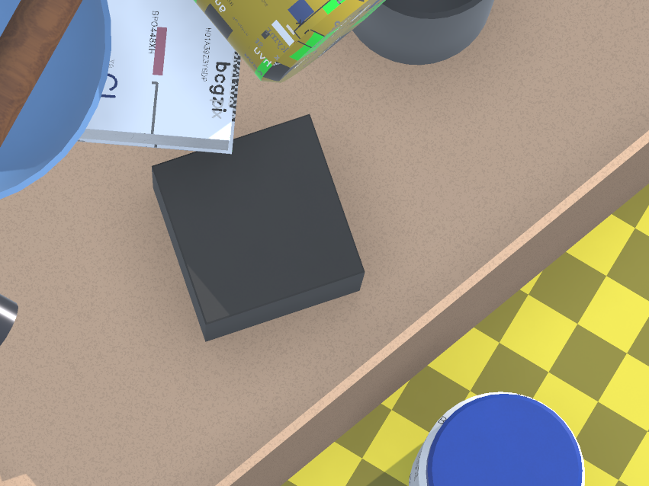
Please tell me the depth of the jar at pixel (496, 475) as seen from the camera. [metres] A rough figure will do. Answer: 1.6 m.
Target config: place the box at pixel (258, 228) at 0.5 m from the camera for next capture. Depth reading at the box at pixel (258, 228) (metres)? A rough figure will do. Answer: 1.7 m.
